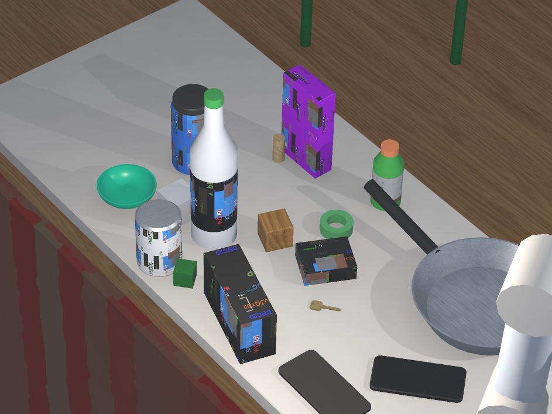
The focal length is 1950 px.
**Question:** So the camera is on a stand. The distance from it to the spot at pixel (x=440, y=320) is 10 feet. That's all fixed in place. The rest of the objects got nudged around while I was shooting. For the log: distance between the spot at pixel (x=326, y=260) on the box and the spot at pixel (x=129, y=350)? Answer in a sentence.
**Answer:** The vector from the spot at pixel (x=326, y=260) on the box to the spot at pixel (x=129, y=350) has a length of 2.7 feet.

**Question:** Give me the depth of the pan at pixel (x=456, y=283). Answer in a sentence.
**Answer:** Along the camera's viewing axis, the pan at pixel (x=456, y=283) is 10.2 feet out.

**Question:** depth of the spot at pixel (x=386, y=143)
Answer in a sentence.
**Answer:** The spot at pixel (x=386, y=143) has a depth from the camera of 10.4 feet.

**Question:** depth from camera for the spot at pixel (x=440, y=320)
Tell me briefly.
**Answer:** The depth of the spot at pixel (x=440, y=320) is 10 feet.

